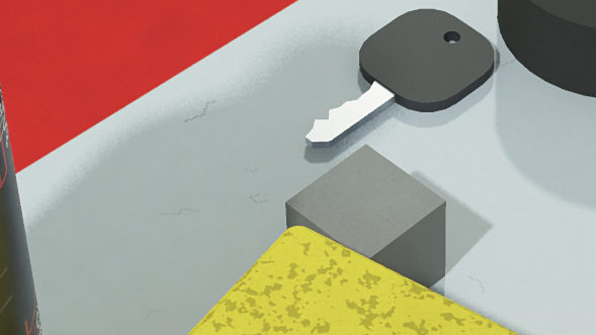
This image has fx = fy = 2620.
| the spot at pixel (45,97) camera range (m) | 1.629 |
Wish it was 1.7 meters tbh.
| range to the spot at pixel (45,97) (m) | 1.629 |
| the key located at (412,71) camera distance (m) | 0.607 |
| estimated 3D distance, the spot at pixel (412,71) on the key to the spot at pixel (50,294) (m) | 0.102 |
